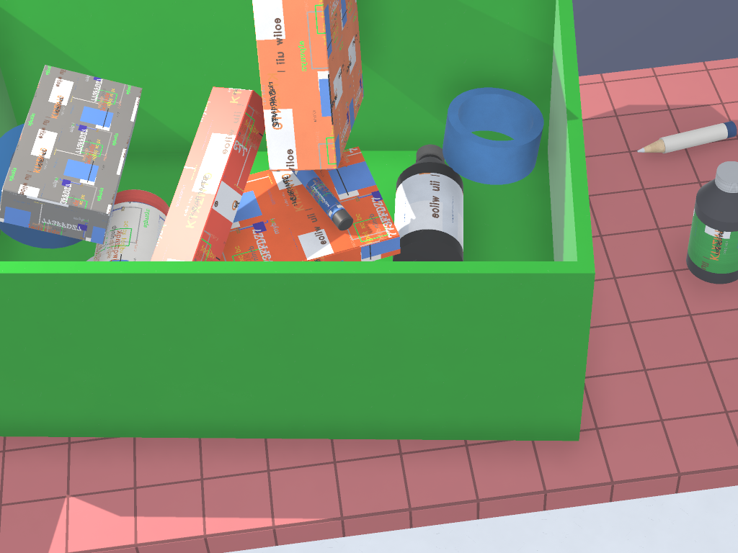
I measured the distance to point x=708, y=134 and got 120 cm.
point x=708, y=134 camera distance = 120 cm
